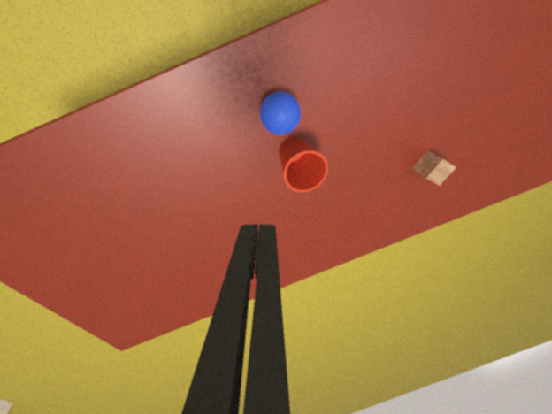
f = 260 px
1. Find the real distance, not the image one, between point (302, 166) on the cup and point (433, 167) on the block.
9.8 inches.
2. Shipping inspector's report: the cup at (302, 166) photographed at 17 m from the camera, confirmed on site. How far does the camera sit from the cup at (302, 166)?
Roughly 16.8 inches. The 17 m figure must have the wrong number or unit.
